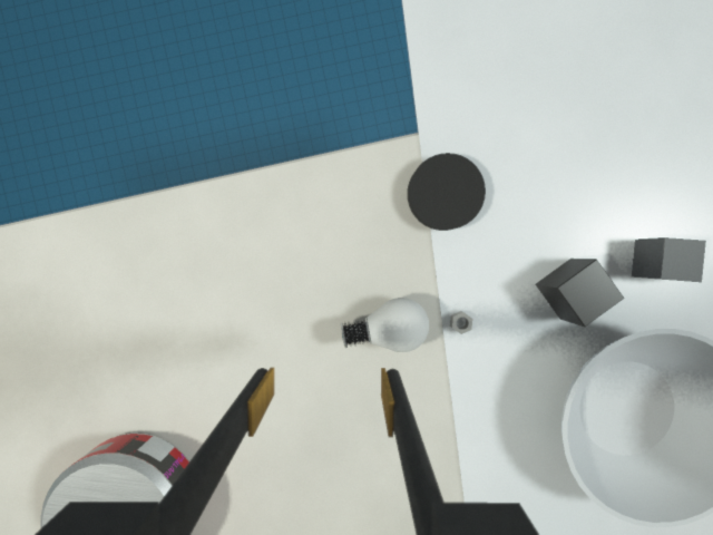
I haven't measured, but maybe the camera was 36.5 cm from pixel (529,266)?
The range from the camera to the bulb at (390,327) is 23.1 cm.
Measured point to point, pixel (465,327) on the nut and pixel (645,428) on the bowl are 13.8 cm apart.
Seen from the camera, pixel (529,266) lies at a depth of 26.1 cm.
